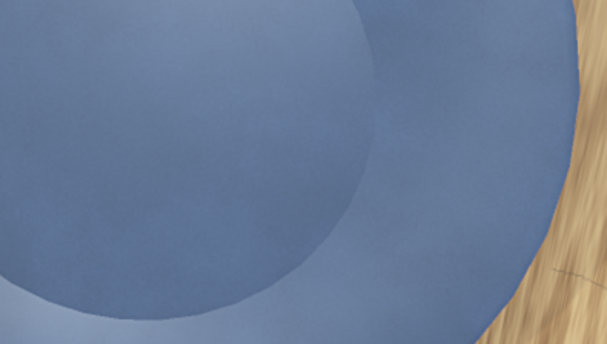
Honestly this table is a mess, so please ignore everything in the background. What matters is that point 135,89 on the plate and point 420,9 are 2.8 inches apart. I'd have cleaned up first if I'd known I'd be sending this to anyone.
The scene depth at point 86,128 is 8.7 inches.
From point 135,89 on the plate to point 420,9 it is 2.8 inches.
